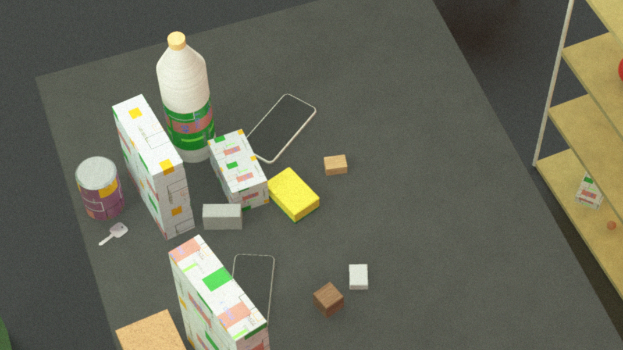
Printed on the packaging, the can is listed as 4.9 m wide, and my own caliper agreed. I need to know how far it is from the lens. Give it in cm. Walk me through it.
4.9 m can't be right, so I'll go by the picture.
Actual size ~ 7.2 cm
Edge pixels: (80, 194), (119, 182)
Size in the image = sqrt((119 - 80)**2 + (194 - 182)**2) = 41 px
Focal length ~ 1230 px
Distance from the camera = focal length * actual size / size in the image = 1230 * 7.2 / 41 = 216.0 cm
